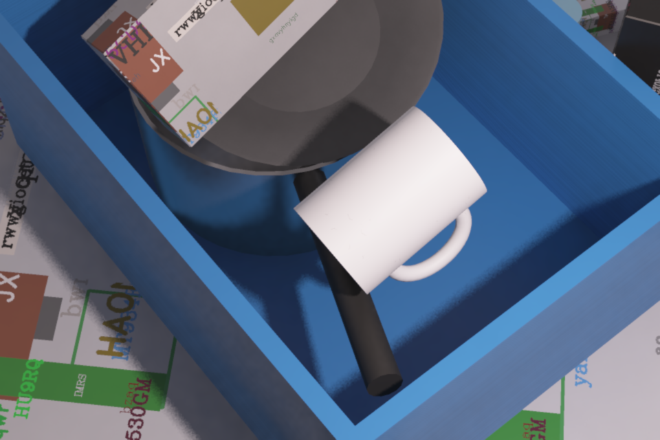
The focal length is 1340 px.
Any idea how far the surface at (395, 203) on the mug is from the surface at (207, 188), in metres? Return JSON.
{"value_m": 0.19}
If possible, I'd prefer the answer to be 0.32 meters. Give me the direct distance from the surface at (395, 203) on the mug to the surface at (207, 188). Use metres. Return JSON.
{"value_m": 0.19}
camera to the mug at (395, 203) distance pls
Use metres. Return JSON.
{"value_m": 0.76}
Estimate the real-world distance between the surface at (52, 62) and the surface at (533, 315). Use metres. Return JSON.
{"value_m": 0.41}
